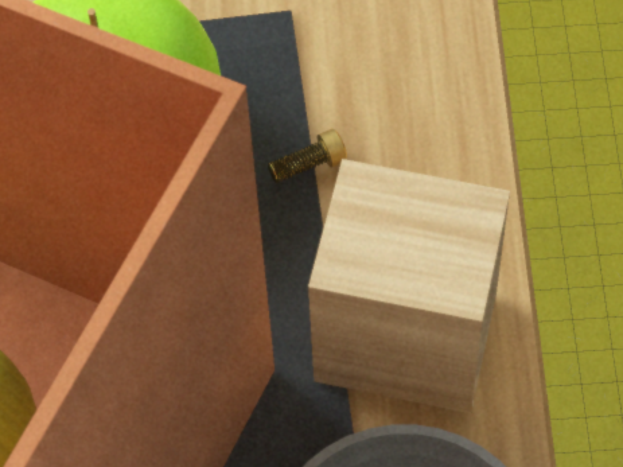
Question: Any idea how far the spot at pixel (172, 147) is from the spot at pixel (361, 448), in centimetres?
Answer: 12.6 cm

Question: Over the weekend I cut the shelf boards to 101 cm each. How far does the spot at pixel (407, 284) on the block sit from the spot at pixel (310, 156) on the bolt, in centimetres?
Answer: 10.3 cm

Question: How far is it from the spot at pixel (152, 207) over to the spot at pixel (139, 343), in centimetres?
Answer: 8.4 cm

